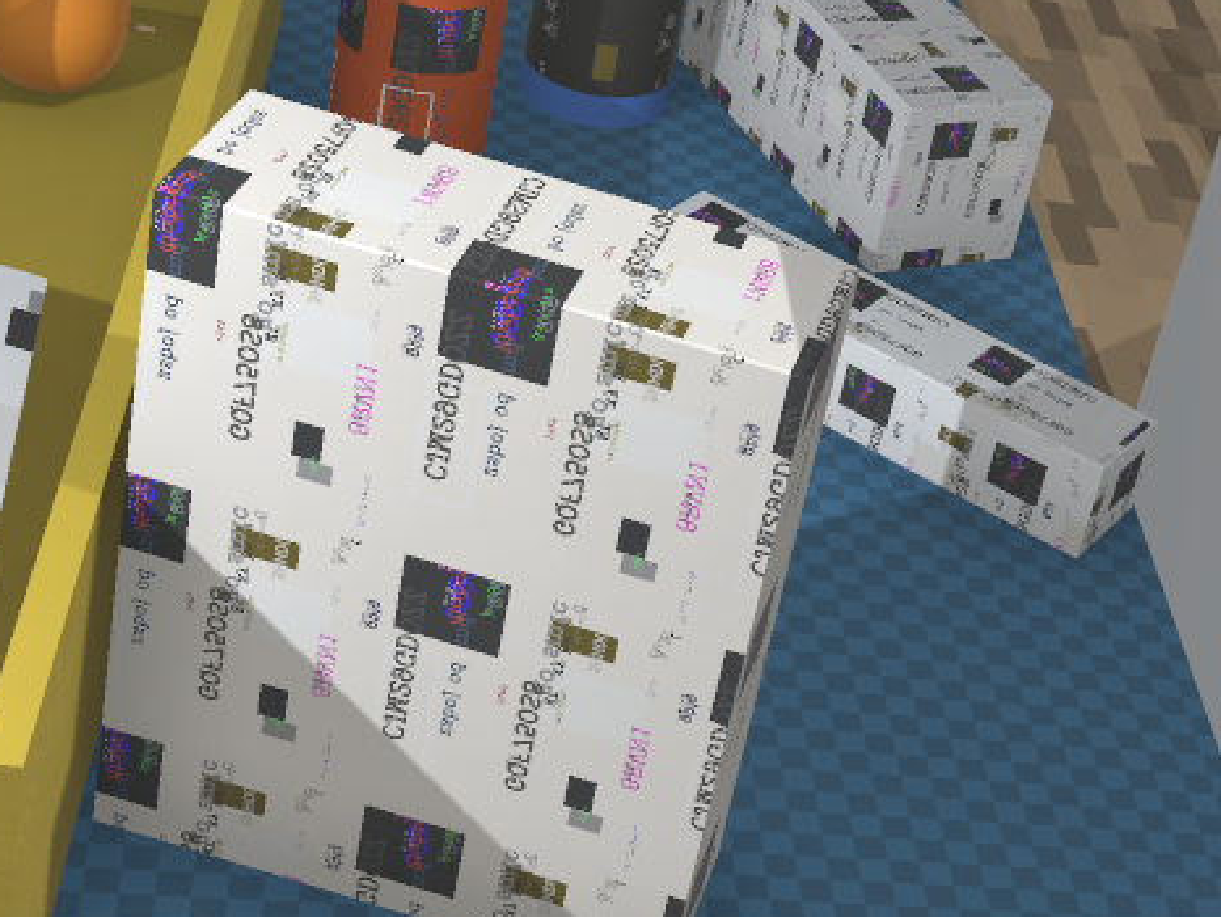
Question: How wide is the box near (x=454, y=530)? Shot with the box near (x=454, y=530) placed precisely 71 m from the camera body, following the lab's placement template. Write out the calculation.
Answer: 71 m can't be right, so I'll go by the picture.
Distance: about 71.2 cm
Opposite edges: (128, 444), (772, 632)
Size in the image = sqrt((772 - 128)^2 + (632 - 444)^2) = 671 px
Focal length: about 2800 px
Physical size = distance * size in the image / focal length = 71.2 * 671 / 2800 = 17.1 cm
